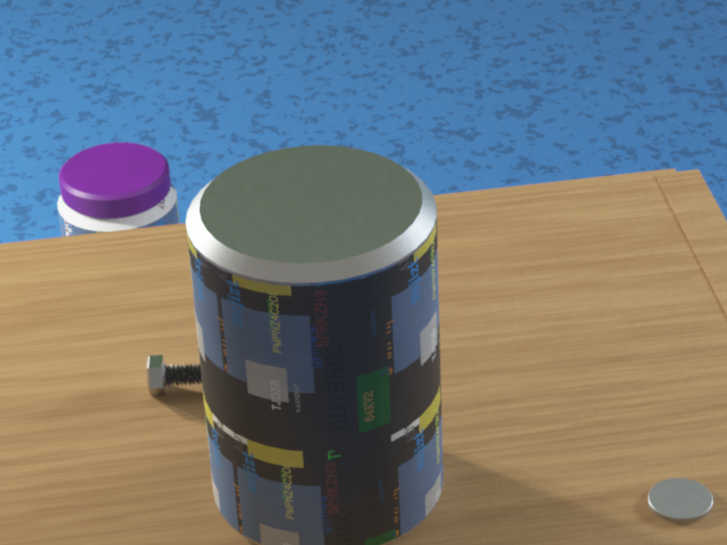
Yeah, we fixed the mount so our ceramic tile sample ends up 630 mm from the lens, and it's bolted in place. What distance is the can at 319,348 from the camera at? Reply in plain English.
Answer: The depth of the can at 319,348 is 621 mm.
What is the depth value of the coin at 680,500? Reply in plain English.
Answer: Measured from the camera, the coin at 680,500 is 683 mm away.
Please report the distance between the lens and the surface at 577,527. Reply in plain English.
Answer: The distance from the camera to the surface at 577,527 is 678 mm.
